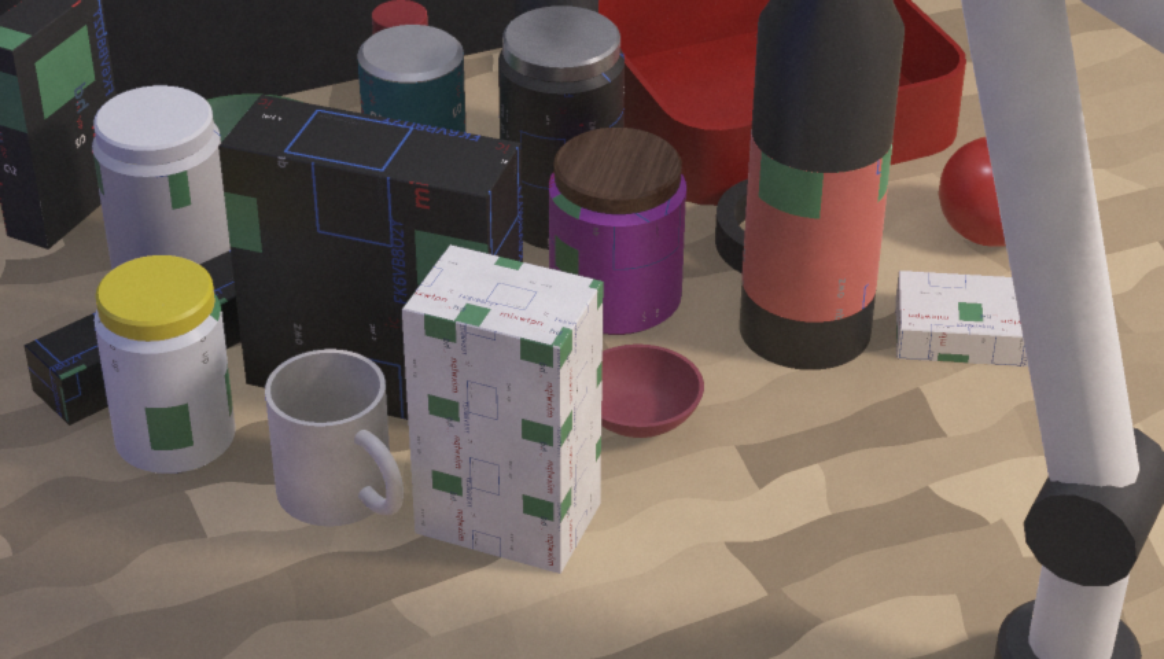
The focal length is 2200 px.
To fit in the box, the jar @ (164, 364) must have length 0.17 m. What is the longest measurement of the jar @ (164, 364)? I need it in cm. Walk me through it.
Distance from the camera: about 132.8 cm
Edges: (149, 257), (180, 472)
Size in the image = sqrt((180 - 149)^2 + (472 - 257)^2) = 217 px
Real size = distance from the camera * size in the image / focal length = 132.8 * 217 / 2200 = 13.1 cm
